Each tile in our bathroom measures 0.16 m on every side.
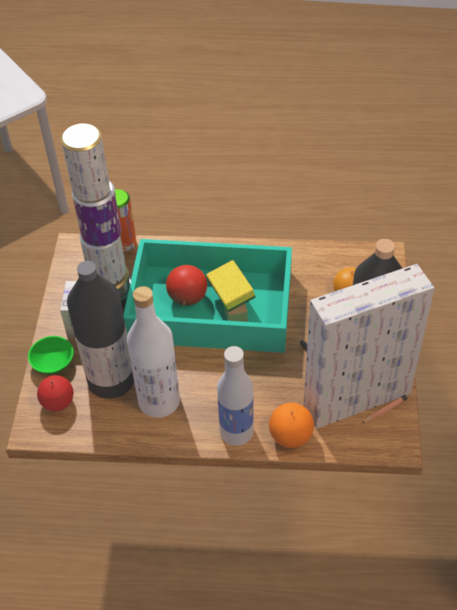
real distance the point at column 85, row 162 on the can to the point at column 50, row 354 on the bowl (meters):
0.41
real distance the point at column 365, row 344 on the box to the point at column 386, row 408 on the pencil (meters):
0.21
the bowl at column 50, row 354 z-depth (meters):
1.73
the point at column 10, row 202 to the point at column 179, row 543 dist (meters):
1.34
